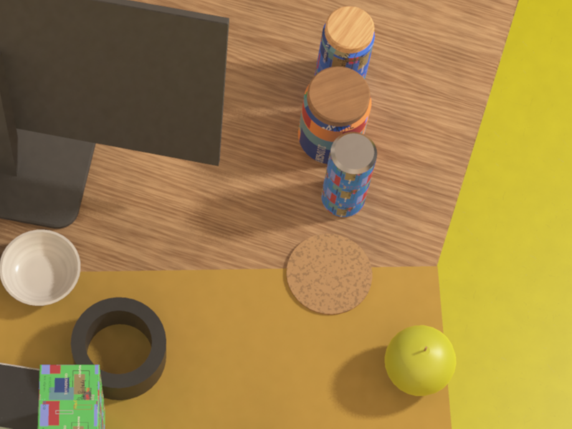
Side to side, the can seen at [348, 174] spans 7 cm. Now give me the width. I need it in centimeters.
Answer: I'll go with the given 7 cm.
